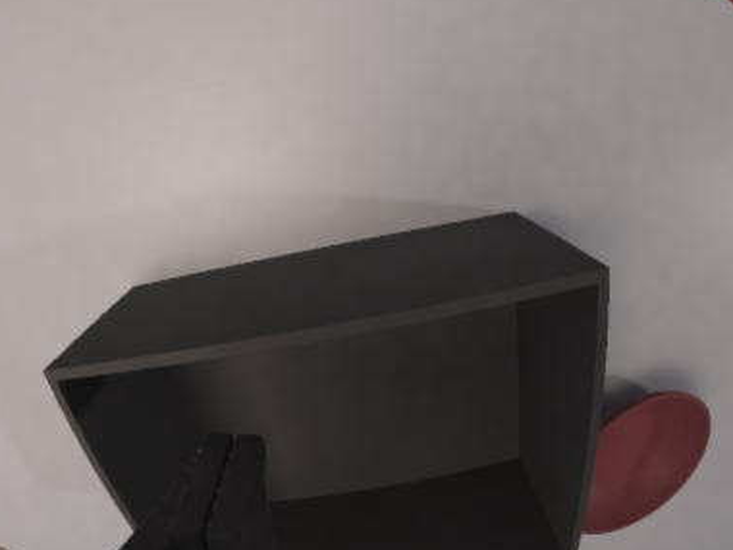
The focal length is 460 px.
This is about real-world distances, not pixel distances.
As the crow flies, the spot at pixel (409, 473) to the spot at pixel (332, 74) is 0.208m.
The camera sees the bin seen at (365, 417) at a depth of 0.229m.
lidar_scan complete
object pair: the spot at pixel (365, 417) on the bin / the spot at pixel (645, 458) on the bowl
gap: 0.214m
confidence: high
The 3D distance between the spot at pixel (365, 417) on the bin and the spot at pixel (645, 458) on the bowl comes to 0.214m.
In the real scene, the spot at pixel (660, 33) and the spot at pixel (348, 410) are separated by 0.271m, point to point.
